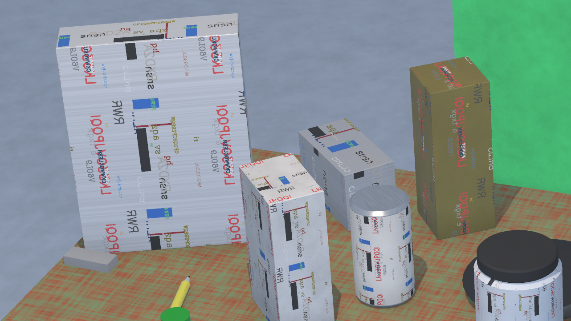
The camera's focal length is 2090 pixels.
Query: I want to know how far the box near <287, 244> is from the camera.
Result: 2.19 m, roughly.
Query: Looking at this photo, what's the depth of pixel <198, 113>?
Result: 2.35 m.
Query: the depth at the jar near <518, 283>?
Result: Approximately 2.06 m.
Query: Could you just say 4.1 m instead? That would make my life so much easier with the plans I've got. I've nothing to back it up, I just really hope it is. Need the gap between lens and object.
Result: The camera is 2.06 m from the jar near <518, 283>.
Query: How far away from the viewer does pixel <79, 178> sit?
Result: It's roughly 2.38 m from the lens.
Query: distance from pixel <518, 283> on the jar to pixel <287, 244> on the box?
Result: Just about 0.26 m.
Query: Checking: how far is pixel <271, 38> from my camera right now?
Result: Maybe 4.5 m.
